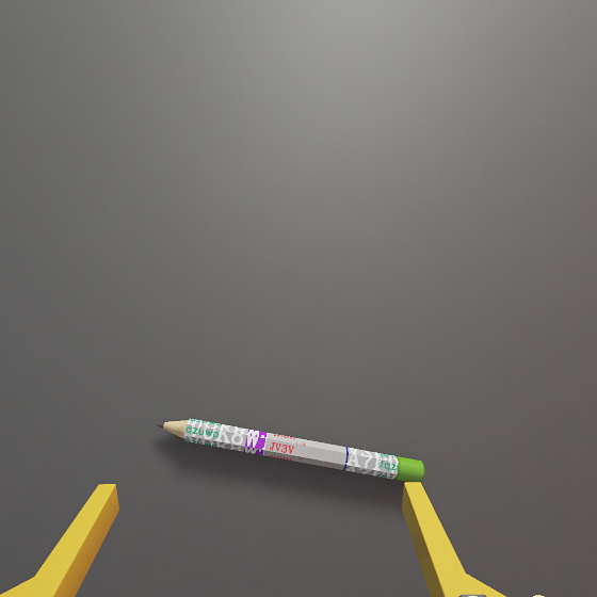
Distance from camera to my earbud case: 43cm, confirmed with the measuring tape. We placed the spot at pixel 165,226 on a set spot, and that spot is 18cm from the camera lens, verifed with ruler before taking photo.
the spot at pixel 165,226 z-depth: 18cm
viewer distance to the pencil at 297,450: 15cm
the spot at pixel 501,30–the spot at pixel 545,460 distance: 21cm
